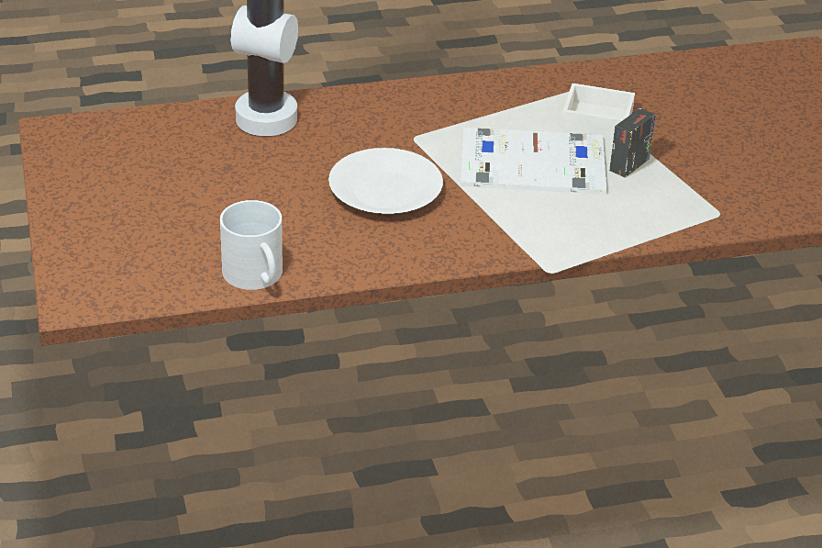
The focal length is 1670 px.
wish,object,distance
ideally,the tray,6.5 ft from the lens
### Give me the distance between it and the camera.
9.4 ft.

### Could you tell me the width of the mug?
0.3 ft.

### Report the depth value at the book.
8.9 ft.

